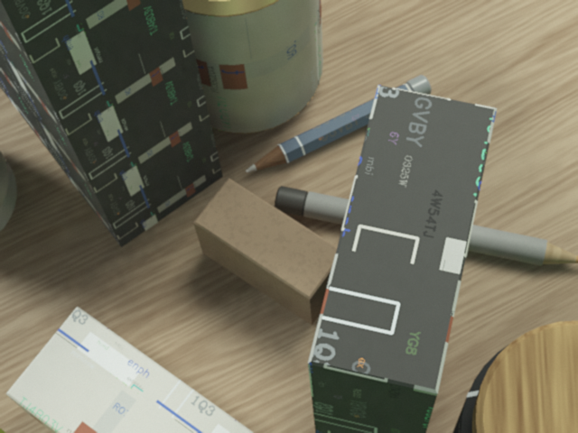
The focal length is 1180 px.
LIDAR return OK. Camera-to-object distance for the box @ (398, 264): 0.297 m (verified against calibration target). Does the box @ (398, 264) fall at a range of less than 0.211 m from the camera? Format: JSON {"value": false}
